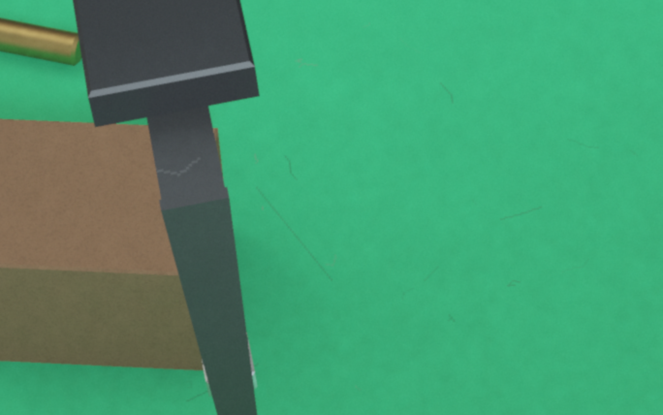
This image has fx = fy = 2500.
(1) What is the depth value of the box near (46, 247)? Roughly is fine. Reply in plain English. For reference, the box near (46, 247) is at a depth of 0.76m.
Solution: The distance between the lens and the box near (46, 247) is 0.76m.
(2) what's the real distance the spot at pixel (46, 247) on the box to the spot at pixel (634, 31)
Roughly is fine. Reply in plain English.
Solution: The 3D distance between the spot at pixel (46, 247) on the box and the spot at pixel (634, 31) comes to 0.24m.
